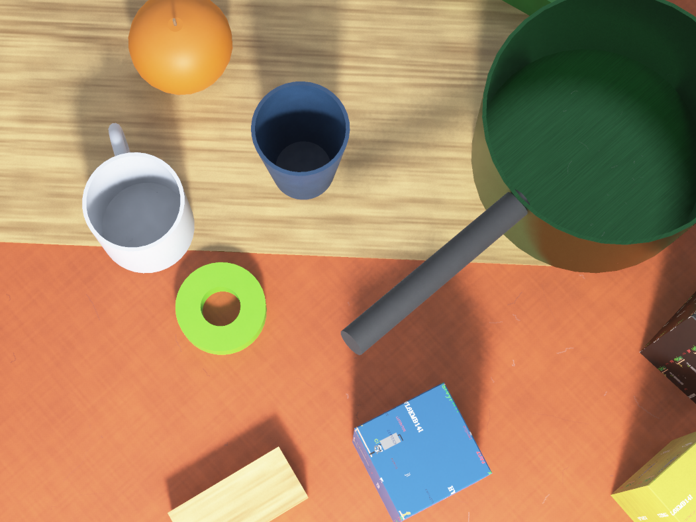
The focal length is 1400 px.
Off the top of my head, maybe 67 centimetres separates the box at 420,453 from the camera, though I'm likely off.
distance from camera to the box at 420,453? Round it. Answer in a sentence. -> The depth at the box at 420,453 is 99 centimetres.
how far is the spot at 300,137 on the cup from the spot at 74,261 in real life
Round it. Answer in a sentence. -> Going straight from the spot at 300,137 on the cup to the spot at 74,261 covers 21 centimetres.
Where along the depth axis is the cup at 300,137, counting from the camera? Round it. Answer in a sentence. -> The depth at the cup at 300,137 is 114 centimetres.
